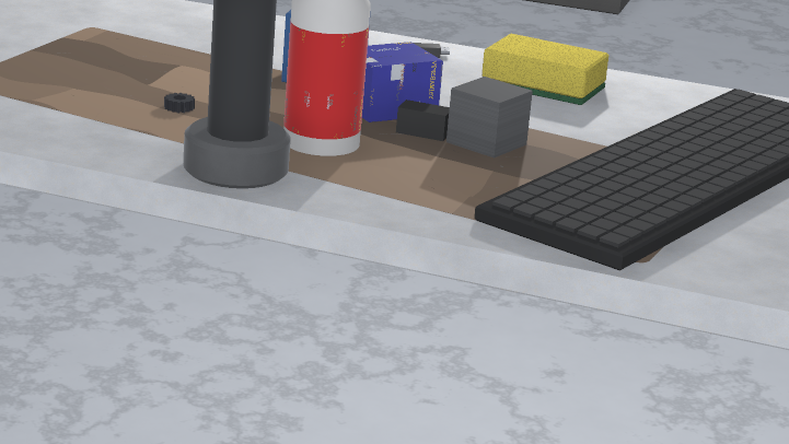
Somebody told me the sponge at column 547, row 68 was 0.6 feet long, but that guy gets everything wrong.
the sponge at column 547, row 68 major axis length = 0.4 feet
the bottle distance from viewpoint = 5.2 feet
